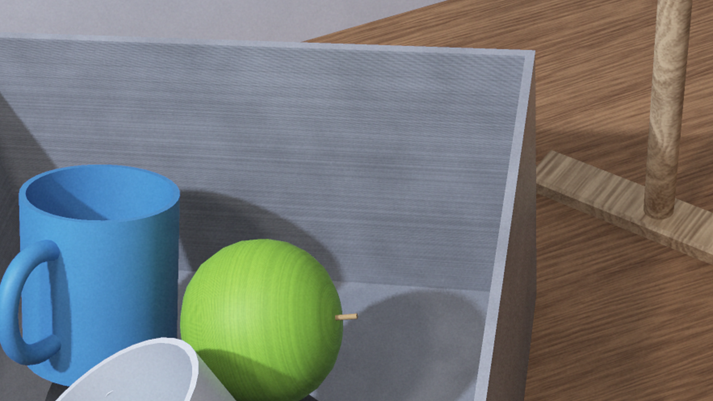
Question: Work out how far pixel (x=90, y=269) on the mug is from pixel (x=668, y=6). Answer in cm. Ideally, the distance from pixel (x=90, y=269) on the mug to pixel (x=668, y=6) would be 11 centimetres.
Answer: Somewhere around 31.1 cm.

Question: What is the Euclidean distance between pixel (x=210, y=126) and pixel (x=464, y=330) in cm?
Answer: Estimated: 17.7 cm.

